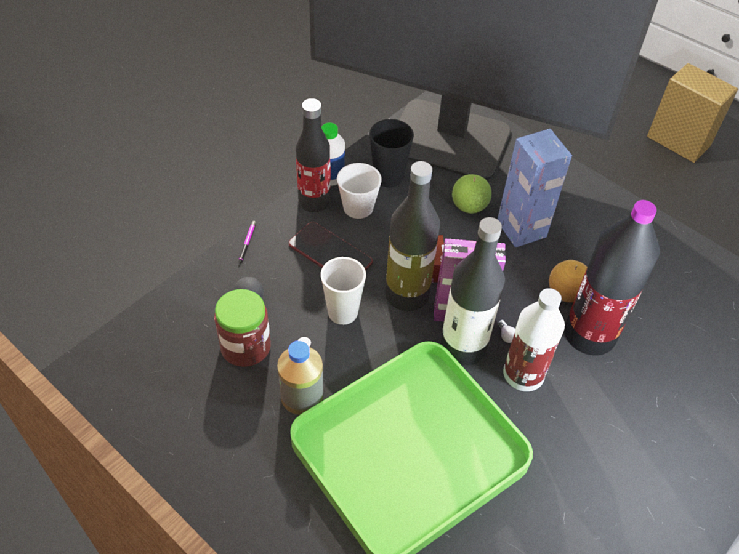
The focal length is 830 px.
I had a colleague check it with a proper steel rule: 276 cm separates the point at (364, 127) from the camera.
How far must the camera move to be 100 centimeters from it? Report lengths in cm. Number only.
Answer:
176
